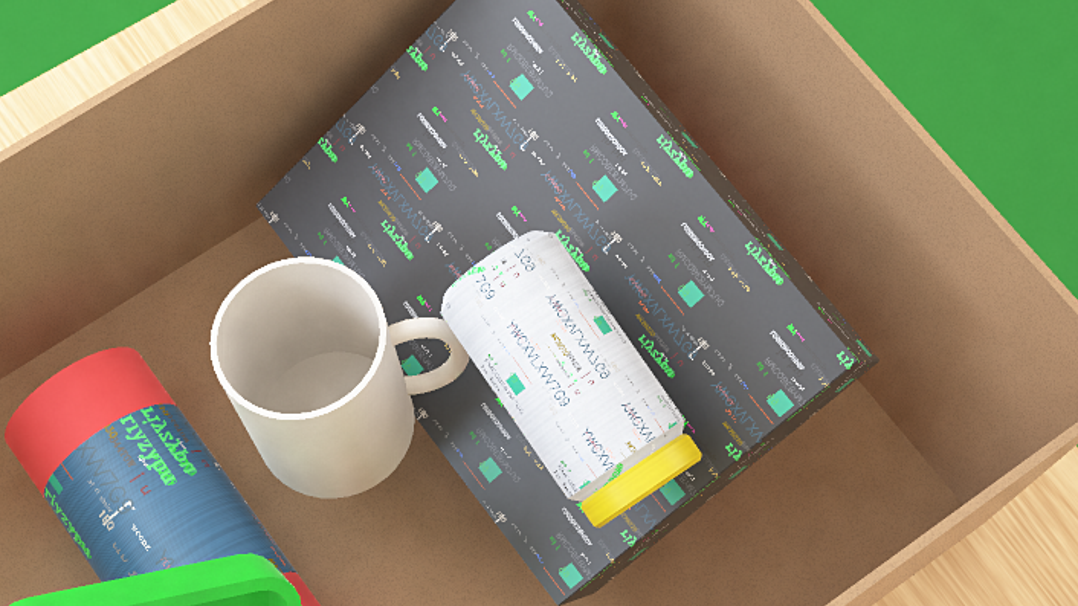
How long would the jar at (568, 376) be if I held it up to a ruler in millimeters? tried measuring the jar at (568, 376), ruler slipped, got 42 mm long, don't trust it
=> 133 mm
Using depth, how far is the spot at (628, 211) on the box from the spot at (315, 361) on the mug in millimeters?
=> 188 mm
